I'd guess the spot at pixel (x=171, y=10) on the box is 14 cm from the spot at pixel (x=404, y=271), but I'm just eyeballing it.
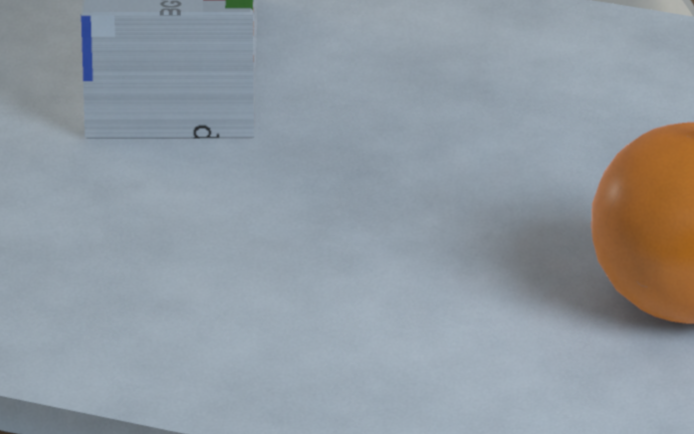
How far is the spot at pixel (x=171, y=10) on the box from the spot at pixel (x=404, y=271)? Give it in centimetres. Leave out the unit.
12.6
